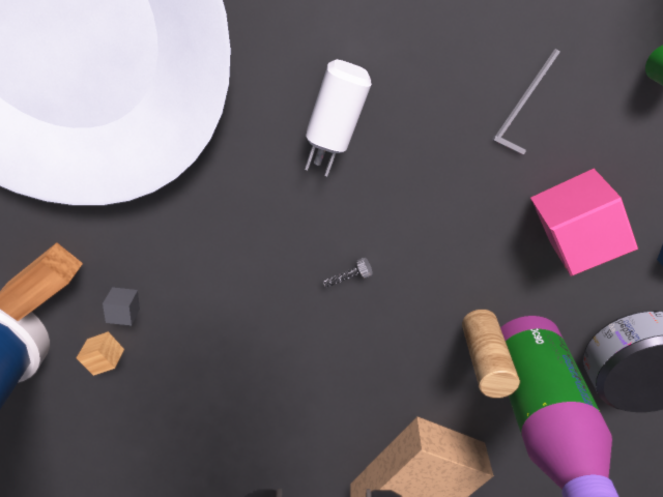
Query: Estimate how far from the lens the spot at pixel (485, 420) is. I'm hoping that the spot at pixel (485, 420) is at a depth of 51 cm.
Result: The spot at pixel (485, 420) sits about 47.9 cm away.
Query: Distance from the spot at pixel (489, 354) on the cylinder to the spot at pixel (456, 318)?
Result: Around 5.1 cm.
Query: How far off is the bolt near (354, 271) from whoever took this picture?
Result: Close to 37.5 cm.
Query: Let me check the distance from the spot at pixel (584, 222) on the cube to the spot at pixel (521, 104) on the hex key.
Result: ~8 cm
